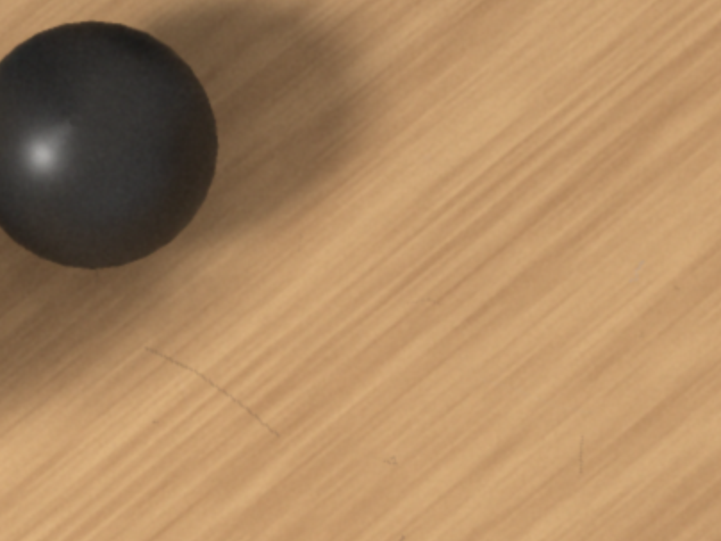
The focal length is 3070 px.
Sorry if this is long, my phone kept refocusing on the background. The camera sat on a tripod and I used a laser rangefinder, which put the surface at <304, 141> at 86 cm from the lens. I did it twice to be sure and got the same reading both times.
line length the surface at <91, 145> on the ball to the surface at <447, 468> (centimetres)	13.6
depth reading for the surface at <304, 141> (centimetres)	86
